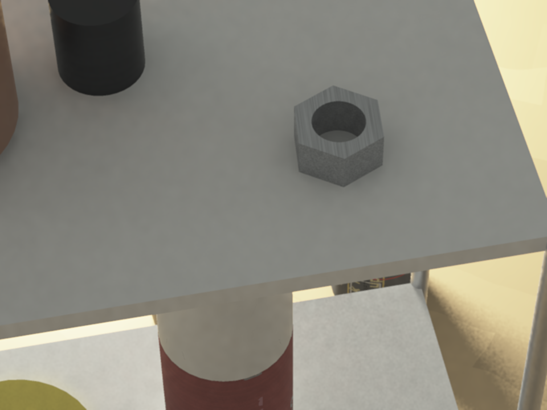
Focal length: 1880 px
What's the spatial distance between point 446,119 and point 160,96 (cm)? 11 cm
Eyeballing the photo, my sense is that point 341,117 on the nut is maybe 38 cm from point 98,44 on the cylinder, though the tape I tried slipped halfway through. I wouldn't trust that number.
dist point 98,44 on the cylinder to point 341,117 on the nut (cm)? 10 cm
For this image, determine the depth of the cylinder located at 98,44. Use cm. 72 cm
